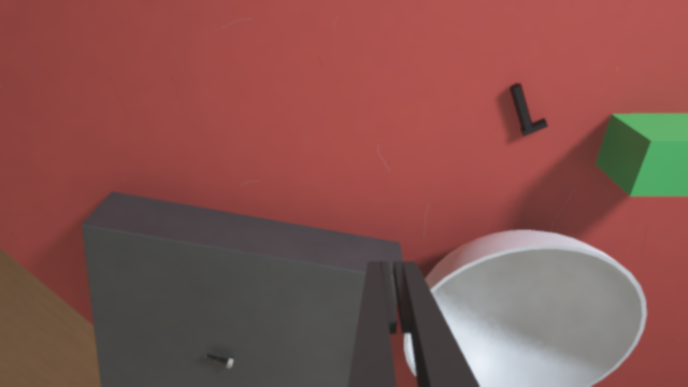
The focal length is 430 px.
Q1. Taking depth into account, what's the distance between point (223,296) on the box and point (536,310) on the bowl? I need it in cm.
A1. Approx. 27.1 cm.

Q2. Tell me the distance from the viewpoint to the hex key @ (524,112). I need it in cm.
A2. Approx. 29.4 cm.

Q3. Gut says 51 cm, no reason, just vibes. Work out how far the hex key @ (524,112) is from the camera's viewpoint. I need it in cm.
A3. Approx. 29.4 cm.

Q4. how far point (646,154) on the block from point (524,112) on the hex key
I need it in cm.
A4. Approx. 7.6 cm.

